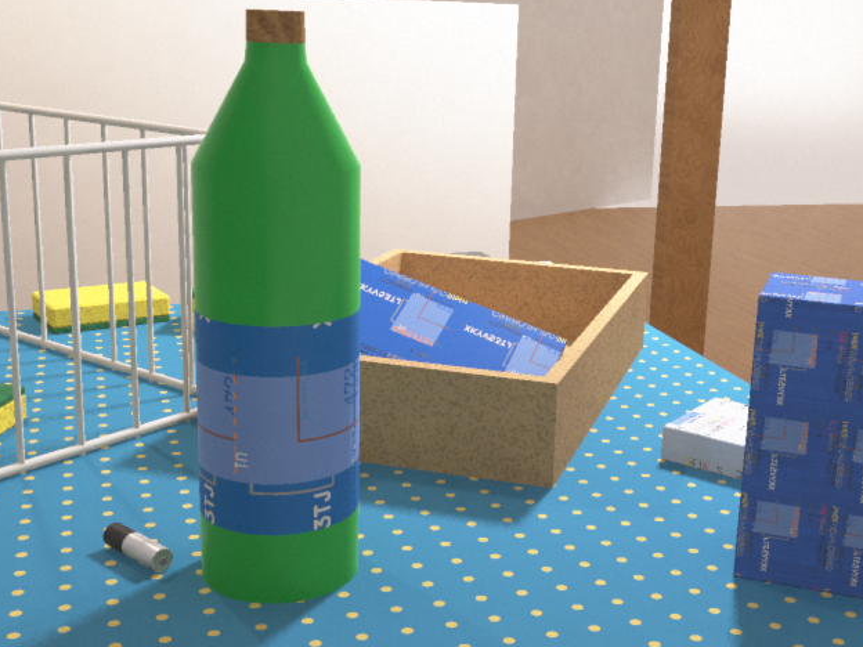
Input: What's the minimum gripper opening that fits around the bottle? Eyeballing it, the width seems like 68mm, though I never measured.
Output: 84mm
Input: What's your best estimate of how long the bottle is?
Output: 312mm
